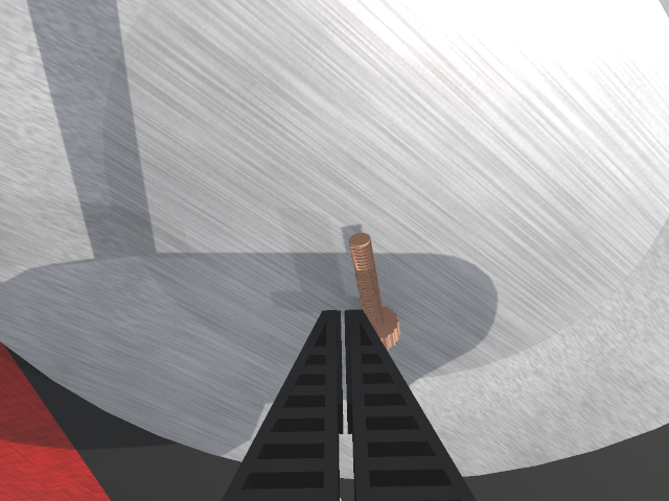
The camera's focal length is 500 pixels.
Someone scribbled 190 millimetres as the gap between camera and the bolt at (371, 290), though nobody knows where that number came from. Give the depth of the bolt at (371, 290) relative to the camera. 139 millimetres
